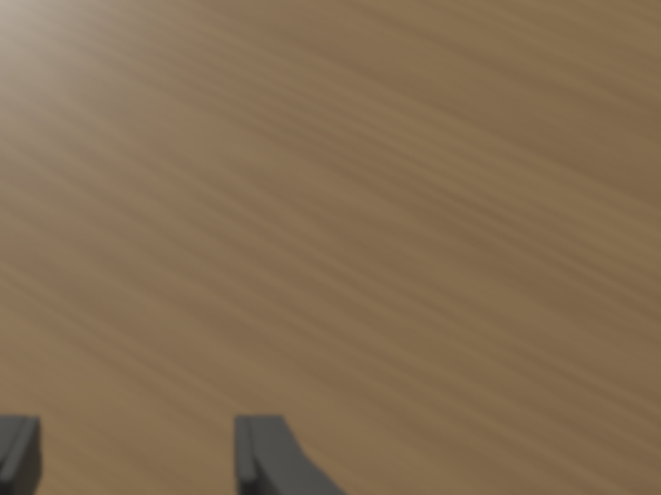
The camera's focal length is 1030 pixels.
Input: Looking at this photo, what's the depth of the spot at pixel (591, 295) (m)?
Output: The camera sees the spot at pixel (591, 295) at a depth of 0.221 m.
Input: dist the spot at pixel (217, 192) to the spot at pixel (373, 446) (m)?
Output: The distance from the spot at pixel (217, 192) to the spot at pixel (373, 446) is 0.067 m.
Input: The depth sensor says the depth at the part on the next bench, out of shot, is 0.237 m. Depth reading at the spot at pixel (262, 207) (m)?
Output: The spot at pixel (262, 207) has a depth from the camera of 0.226 m.
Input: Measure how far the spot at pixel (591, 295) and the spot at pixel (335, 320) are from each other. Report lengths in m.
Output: The 3D distance between the spot at pixel (591, 295) and the spot at pixel (335, 320) comes to 0.053 m.
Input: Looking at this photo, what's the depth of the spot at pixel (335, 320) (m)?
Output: The z-distance from the camera to the spot at pixel (335, 320) is 0.212 m.
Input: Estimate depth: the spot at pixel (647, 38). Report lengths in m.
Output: Relative to the camera, the spot at pixel (647, 38) sits at a depth of 0.261 m.
